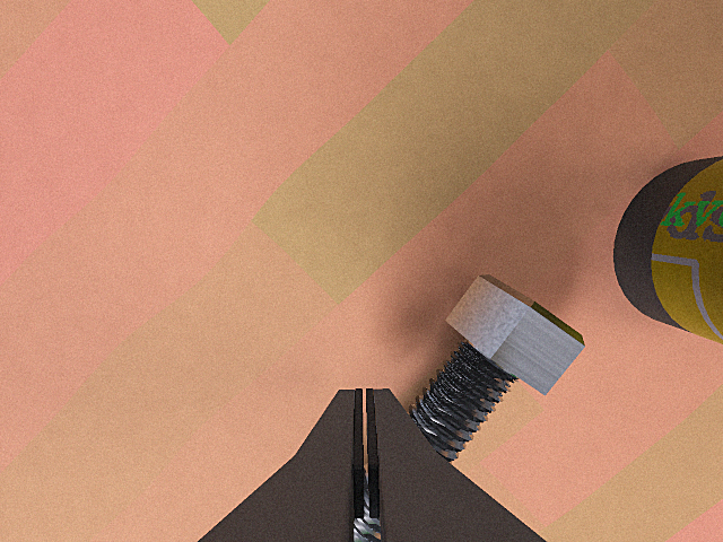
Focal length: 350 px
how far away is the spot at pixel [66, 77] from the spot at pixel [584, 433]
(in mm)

203

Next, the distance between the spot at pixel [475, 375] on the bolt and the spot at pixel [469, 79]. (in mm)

87

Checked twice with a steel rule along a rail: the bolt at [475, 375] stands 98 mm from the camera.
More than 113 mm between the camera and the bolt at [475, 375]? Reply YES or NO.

NO

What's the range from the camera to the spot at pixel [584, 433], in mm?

127

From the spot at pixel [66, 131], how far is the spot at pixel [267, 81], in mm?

61

